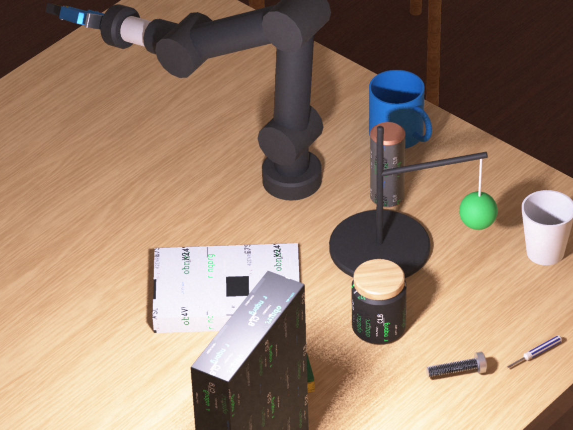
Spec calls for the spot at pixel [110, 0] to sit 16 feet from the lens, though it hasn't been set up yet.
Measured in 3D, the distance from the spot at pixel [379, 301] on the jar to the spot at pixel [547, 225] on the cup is 1 foot.
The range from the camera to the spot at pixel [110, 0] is 17.4 feet.
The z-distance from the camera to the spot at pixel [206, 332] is 10.6 feet.
